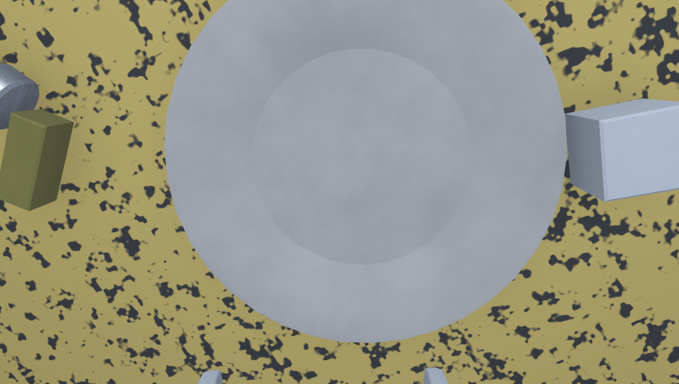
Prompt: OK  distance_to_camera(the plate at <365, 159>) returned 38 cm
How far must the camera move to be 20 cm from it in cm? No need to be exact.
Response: 18 cm

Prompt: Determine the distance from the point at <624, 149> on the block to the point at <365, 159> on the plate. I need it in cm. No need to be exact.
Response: 19 cm

